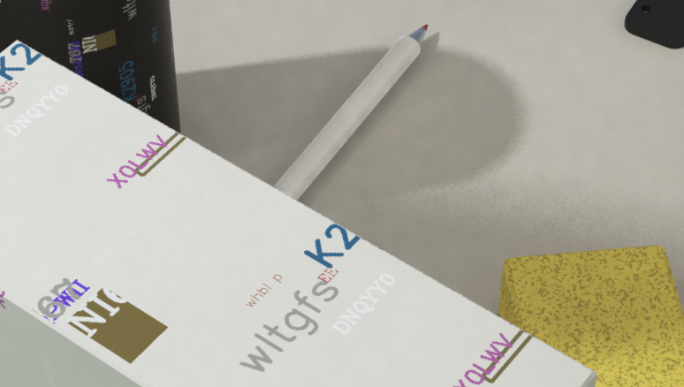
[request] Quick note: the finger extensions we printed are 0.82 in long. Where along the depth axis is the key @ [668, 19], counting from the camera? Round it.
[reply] ~31 in
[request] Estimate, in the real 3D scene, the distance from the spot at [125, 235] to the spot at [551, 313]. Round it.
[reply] ~9 in
